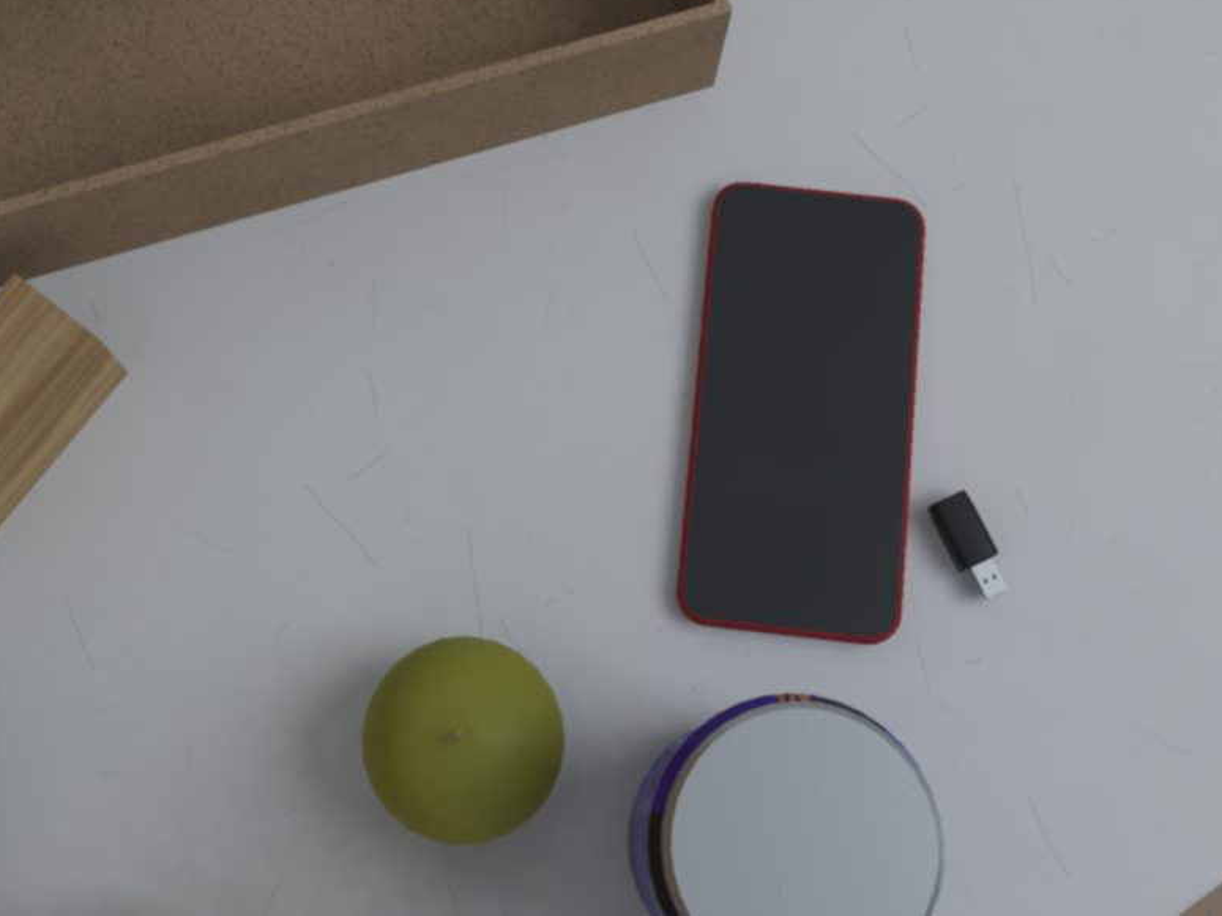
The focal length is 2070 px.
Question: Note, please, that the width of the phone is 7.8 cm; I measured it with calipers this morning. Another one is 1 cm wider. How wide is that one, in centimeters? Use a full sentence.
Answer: That would be 8.8 cm.

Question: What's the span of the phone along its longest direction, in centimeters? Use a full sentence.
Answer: The overall length of the phone works out to 16 cm.

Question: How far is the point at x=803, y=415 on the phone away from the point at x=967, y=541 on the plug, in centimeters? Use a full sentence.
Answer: The distance from the point at x=803, y=415 on the phone to the point at x=967, y=541 on the plug is 7.1 cm.

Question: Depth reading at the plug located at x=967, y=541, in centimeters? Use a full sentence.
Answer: The camera sees the plug located at x=967, y=541 at a depth of 71.4 cm.

